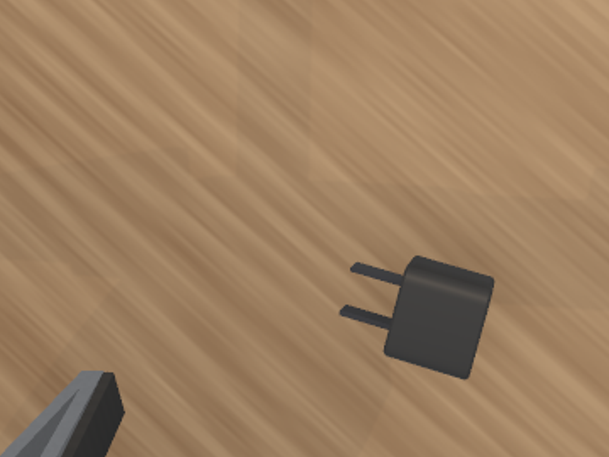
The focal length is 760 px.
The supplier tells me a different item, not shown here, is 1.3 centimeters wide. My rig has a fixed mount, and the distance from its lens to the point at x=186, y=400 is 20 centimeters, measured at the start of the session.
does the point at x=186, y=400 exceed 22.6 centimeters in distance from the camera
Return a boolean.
False
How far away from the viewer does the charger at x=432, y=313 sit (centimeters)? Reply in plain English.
That's 16.1 centimeters.
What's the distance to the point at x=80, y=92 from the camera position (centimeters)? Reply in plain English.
The camera is 19.5 centimeters from the point at x=80, y=92.
